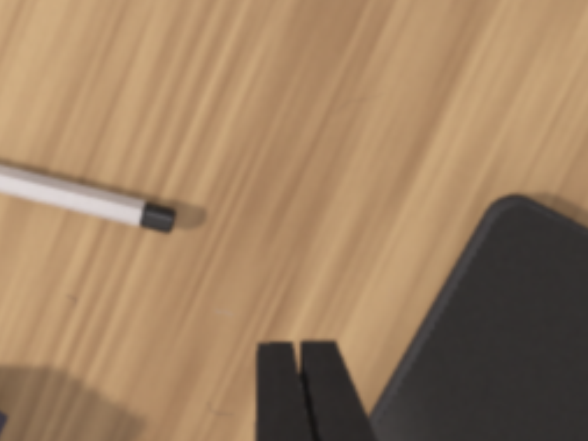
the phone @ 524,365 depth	12.8 in.
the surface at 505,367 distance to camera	12.8 in.
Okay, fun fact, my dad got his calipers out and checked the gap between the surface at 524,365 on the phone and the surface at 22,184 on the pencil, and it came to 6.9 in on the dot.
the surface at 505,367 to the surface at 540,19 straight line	4.5 in.
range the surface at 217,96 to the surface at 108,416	4.6 in.
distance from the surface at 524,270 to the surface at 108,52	6 in.
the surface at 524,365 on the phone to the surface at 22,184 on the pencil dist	6.9 in.
